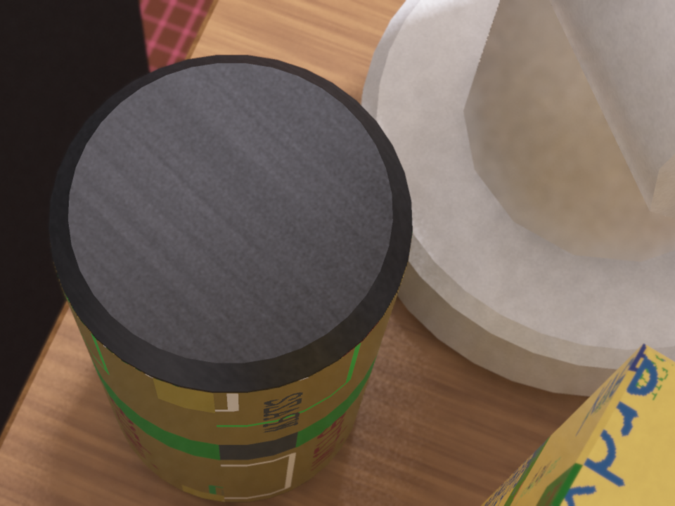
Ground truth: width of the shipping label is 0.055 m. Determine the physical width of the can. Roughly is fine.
0.06 m.
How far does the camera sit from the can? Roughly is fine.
0.23 m.
